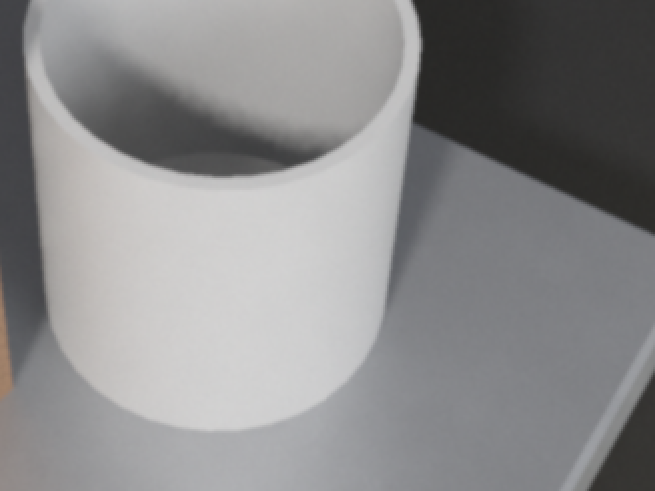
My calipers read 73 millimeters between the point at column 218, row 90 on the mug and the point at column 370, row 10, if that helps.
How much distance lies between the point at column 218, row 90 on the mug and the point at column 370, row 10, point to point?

From what you told me, 73 millimeters.

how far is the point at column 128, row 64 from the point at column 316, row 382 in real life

It comes to 102 millimeters.

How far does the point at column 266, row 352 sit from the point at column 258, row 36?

93 millimeters

